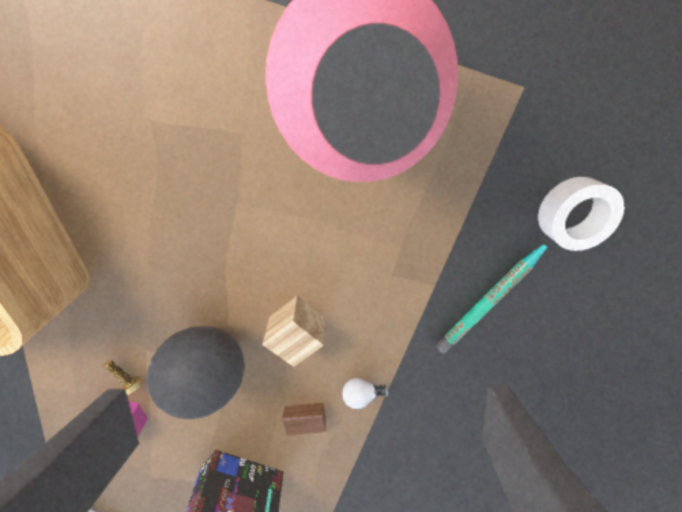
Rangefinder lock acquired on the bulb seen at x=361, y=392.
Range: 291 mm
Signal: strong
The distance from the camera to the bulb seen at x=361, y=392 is 291 mm.
